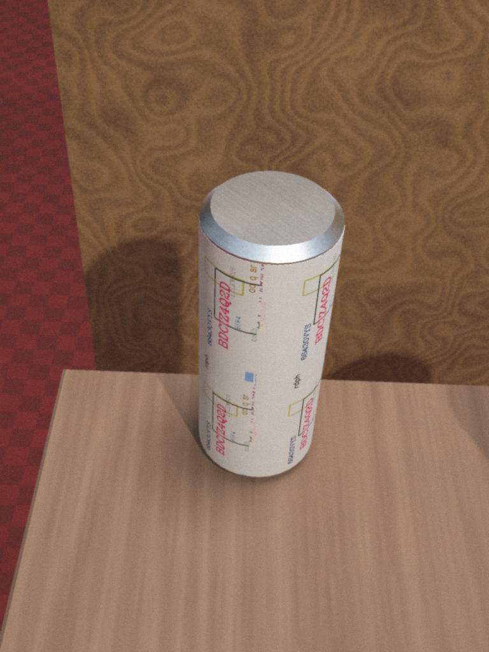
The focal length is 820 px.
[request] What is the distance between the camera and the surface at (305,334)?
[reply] Depth: 12.2 inches.
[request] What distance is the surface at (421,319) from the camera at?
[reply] About 21.3 inches from the camera.
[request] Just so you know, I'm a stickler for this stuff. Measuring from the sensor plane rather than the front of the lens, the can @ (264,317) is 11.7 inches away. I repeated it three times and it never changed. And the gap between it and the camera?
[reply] The depth is 11.7 inches.
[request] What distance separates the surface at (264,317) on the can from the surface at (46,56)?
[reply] I get 74 inches.
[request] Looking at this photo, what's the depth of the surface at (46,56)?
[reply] The camera is 78.4 inches from the surface at (46,56).
